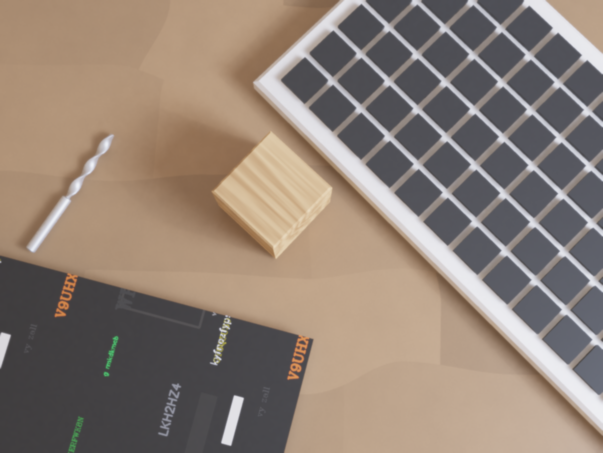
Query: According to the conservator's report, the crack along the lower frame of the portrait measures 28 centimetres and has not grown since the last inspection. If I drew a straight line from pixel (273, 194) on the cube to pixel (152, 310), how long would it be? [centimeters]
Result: 8
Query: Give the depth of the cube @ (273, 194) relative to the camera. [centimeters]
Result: 40.6
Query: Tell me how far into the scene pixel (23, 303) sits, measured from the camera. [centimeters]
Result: 42.7
